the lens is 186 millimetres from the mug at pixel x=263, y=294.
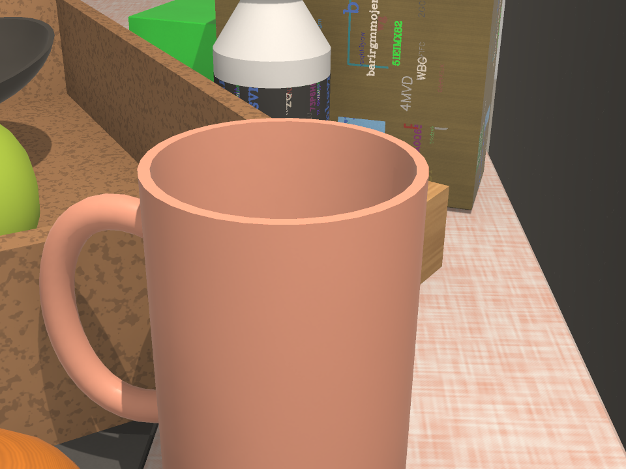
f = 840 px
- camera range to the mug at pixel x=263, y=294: 186 millimetres
